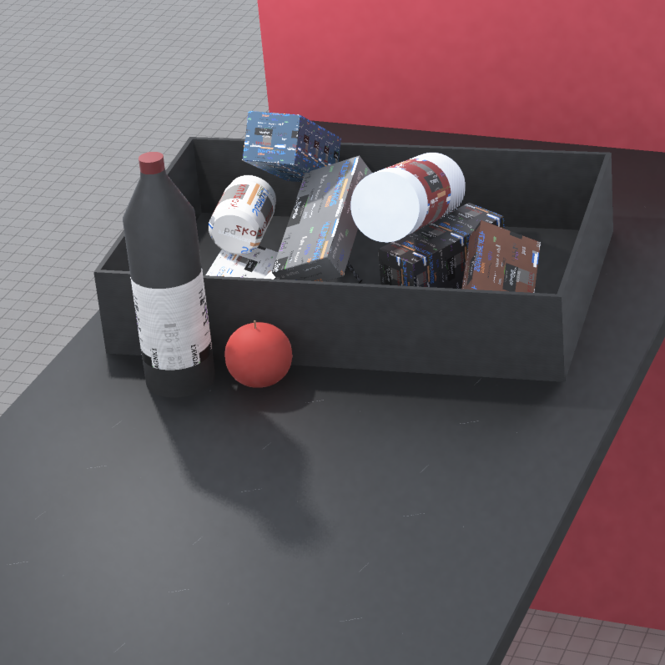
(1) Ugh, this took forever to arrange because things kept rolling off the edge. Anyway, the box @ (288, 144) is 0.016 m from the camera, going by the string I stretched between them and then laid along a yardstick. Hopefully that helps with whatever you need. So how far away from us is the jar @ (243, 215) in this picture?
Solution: Around 3 m
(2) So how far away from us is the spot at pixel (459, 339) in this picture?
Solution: Around 2.8 m
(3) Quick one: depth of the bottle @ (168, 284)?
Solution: Around 2.8 m
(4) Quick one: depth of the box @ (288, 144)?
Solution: 0.016 m can't be right. It looks like about 3 m.
